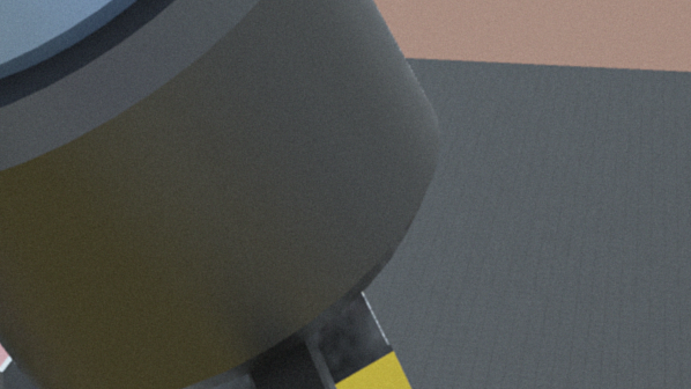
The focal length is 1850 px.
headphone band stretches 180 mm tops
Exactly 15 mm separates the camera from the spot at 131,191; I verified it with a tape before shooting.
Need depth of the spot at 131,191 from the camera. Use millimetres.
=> 15 mm can't be right. It looks like about 202 mm.
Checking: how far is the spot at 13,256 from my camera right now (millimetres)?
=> Roughly 209 mm.
